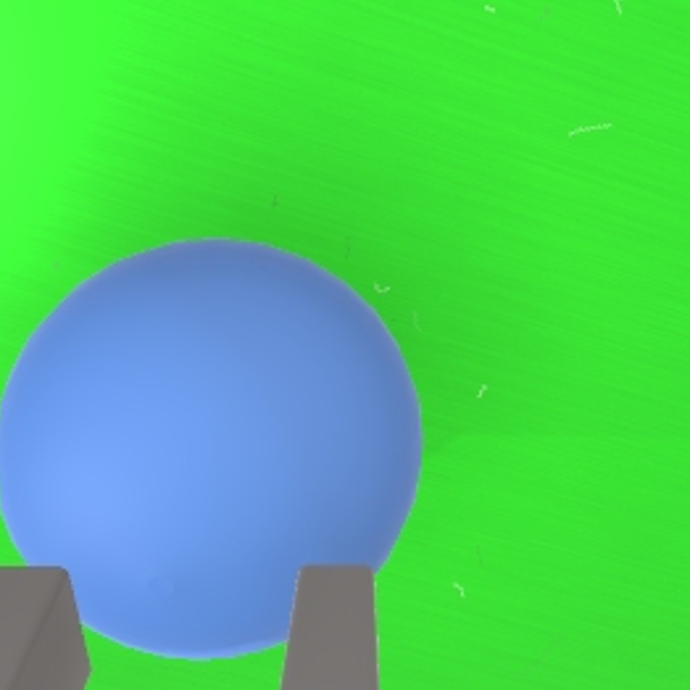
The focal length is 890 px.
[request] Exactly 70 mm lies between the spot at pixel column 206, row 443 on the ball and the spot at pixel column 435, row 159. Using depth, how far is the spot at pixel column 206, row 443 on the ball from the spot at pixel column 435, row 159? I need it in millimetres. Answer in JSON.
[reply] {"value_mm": 70}
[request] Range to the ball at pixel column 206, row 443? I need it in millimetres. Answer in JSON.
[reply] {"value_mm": 117}
